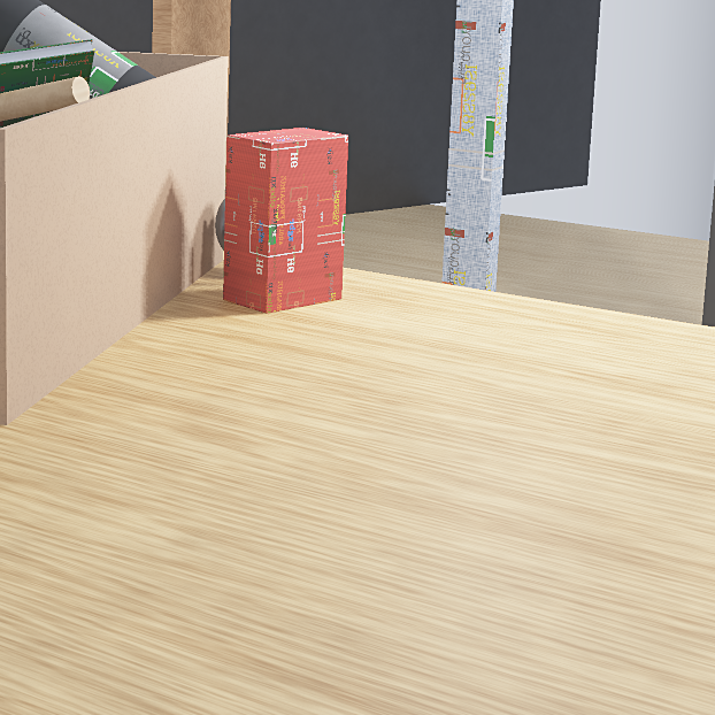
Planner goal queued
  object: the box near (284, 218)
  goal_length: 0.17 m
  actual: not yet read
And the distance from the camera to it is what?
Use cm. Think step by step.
Real size ≈ 17.1 cm
Endpoints: (282, 310), (287, 129)
Size in pixels = √((287 − 282)² + (310 − 129)²) = 181 px
Focal length ≈ 1620 px
Distance from the camera = focal length × real size / size in pixels = 1620 × 17.1 / 181 = 153.0 cm
